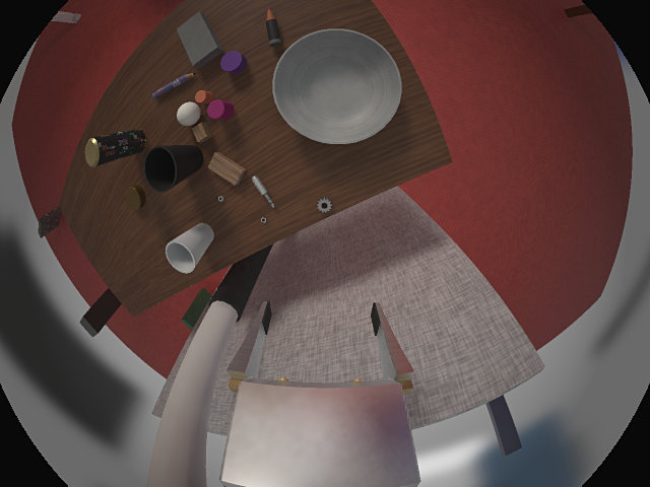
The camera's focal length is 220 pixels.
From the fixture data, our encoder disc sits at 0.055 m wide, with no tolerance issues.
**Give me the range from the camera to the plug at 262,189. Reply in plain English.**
Close to 0.354 m.

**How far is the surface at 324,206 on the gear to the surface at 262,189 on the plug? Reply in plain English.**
Just about 0.11 m.

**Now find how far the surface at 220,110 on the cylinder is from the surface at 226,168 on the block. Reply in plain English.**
Around 0.102 m.

